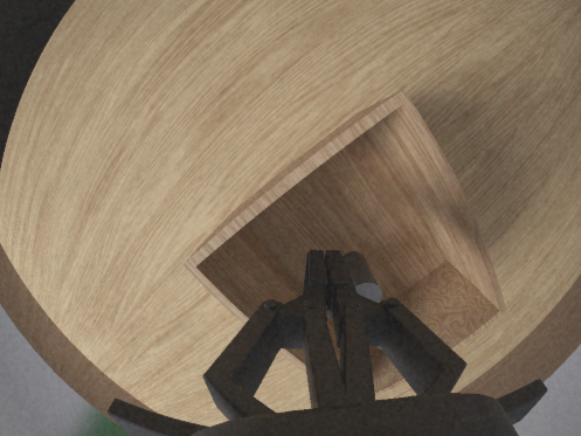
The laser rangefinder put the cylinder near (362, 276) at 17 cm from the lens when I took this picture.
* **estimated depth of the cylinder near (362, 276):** 17 cm
